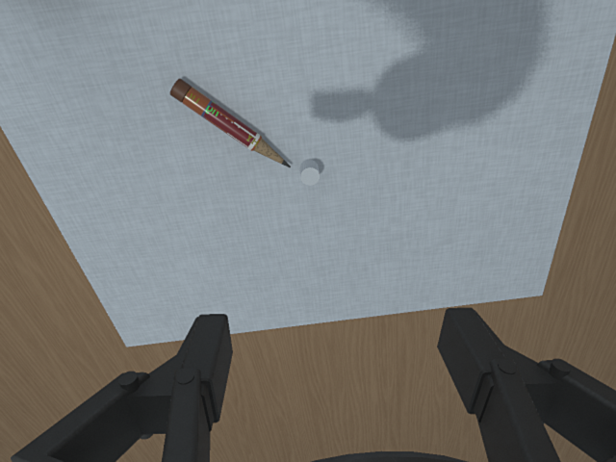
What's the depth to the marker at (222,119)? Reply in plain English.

It's 32.2 centimetres away.

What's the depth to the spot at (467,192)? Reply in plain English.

It's roughly 38.9 centimetres from the lens.

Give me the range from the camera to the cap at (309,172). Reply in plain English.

34.5 centimetres, roughly.

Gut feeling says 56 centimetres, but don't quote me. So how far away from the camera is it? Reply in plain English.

Close to 34.5 centimetres.

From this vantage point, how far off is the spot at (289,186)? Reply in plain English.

About 37.6 centimetres from the camera.

